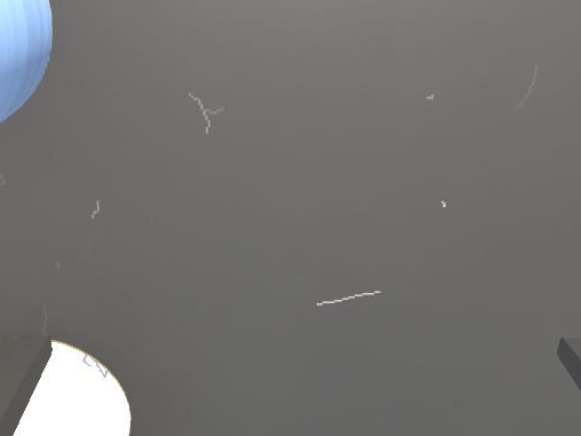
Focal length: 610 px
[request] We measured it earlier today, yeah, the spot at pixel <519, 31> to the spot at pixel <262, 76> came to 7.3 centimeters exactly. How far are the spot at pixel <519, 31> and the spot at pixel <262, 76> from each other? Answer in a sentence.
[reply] In the real scene, the spot at pixel <519, 31> and the spot at pixel <262, 76> are separated by 7.3 centimeters, point to point.
